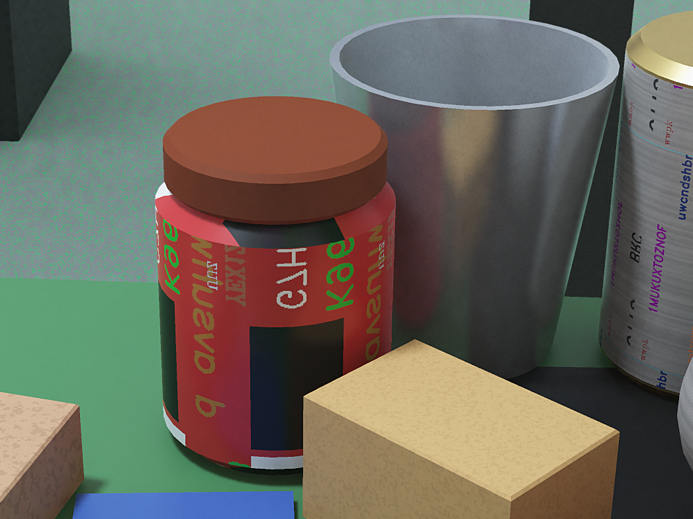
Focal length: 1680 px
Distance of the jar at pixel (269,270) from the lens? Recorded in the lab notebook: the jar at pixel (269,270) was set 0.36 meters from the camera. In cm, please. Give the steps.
Distance ≈ 36.0 cm, as given
Answer: 36.0 cm
